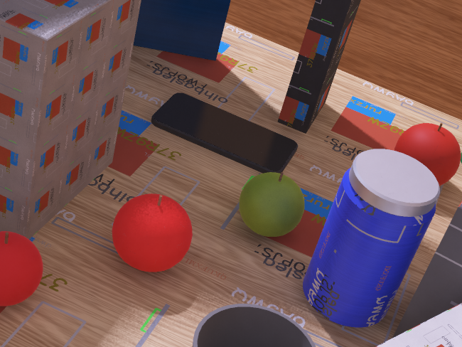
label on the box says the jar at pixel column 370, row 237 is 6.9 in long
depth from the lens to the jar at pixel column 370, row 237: 30.5 in
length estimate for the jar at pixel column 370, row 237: 6.9 in
